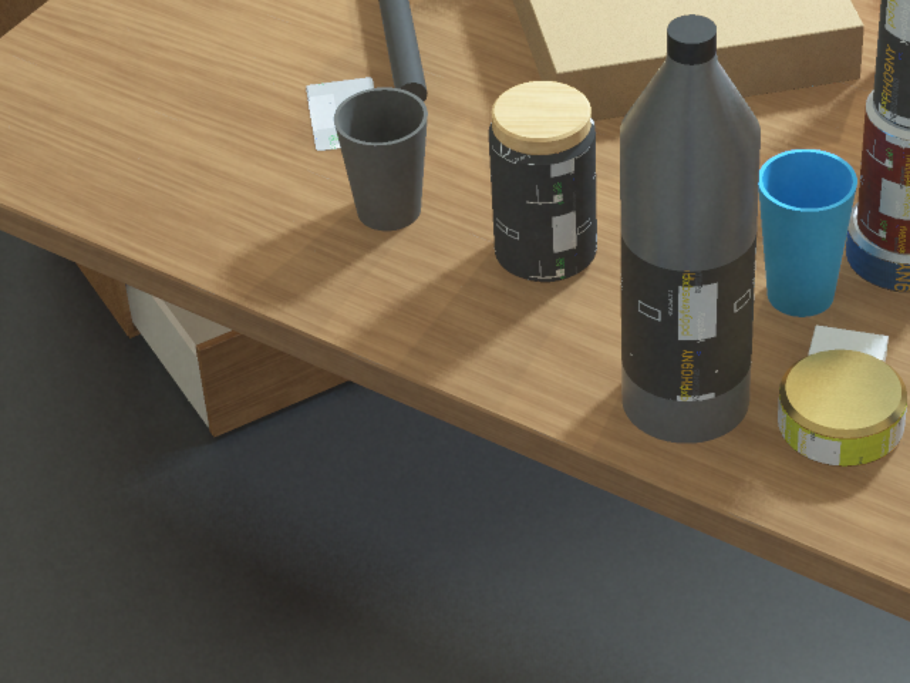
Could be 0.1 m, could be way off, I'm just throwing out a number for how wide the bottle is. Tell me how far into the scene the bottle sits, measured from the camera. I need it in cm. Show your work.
True size ≈ 8.6 cm
Edges: (620, 229), (755, 229)
Size in the image = 755 − 620 = 135 px
Focal length ≈ 2450 px
Distance = focal length × true size ÷ size in the image = 2450 × 8.6 ÷ 135 = 156.1 cm
